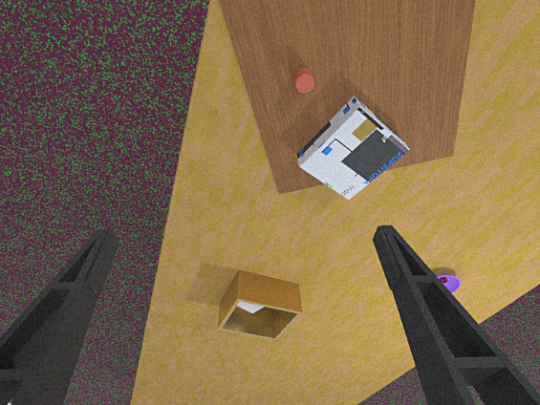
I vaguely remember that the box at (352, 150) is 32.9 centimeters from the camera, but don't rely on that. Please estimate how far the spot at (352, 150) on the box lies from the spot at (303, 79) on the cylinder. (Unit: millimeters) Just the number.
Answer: 109
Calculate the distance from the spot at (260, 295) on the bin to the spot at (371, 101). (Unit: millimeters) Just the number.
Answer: 375
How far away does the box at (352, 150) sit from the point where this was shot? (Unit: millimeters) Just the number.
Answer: 388
